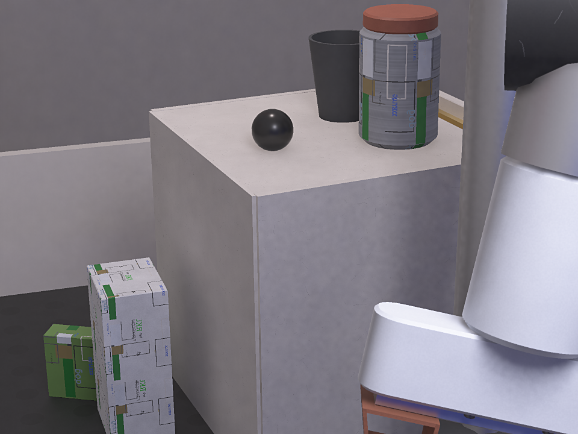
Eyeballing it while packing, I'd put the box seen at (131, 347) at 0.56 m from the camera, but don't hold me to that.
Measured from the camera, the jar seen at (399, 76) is 1.11 m away.
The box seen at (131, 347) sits 1.18 m from the camera.
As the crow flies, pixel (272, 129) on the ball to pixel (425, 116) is 0.14 m.
